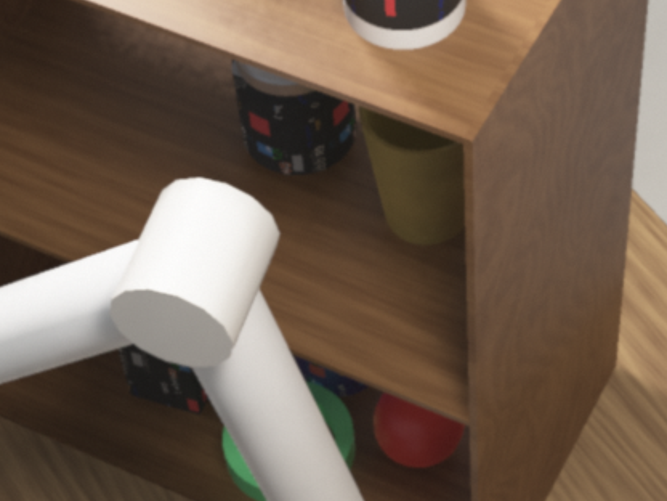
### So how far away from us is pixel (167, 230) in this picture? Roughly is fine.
About 1.13 metres

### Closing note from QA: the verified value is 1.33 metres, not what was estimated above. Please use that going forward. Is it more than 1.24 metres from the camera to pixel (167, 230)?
Yep

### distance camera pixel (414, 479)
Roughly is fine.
About 1.89 metres

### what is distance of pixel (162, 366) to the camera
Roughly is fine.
About 1.9 metres

